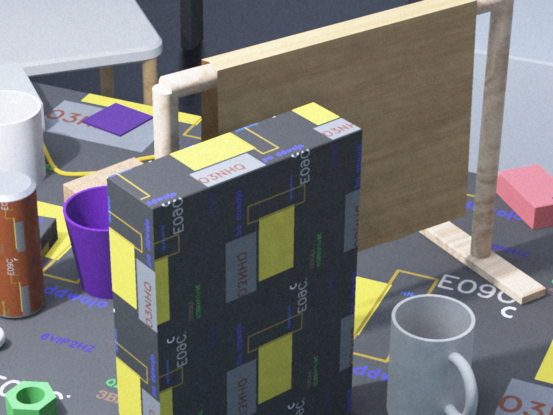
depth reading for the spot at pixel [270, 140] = 1155 mm
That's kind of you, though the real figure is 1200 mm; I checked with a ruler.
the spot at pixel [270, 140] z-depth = 1200 mm
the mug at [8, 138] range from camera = 1689 mm
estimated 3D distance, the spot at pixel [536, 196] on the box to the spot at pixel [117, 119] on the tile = 524 mm
